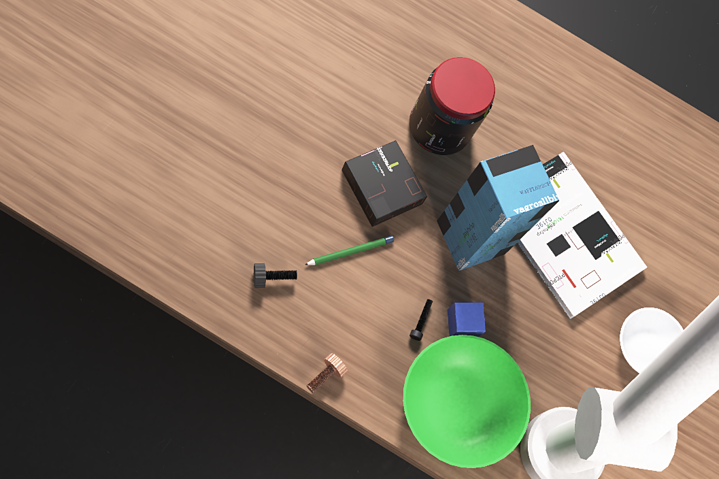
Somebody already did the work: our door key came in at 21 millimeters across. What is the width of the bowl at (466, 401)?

Around 150 millimeters

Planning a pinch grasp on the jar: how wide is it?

Around 81 millimeters

